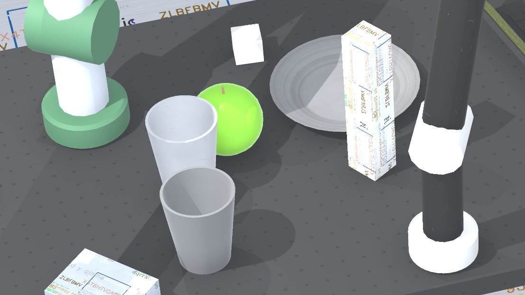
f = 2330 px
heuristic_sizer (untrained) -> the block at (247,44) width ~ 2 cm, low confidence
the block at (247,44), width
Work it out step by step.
Distance from the camera ≈ 273.3 cm
Edge pixels: (232, 46), (262, 42)
Size in pixels = √((262 − 232)² + (46 − 42)²) = 30 px
Real size = distance from the camera × size in pixels / focal length = 273.3 × 30 / 2330 = 3.5 cm
